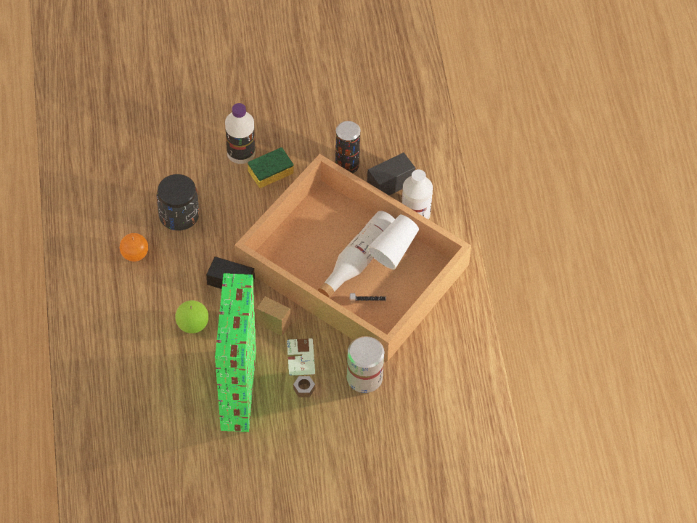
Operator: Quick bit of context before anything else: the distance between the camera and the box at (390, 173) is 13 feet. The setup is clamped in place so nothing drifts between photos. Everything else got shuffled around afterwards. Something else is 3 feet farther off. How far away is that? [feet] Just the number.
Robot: 16
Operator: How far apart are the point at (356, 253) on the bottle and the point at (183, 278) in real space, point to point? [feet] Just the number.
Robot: 1.1
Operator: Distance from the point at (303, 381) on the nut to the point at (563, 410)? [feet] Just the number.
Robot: 3.7
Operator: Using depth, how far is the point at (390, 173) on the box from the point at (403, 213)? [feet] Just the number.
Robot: 0.3
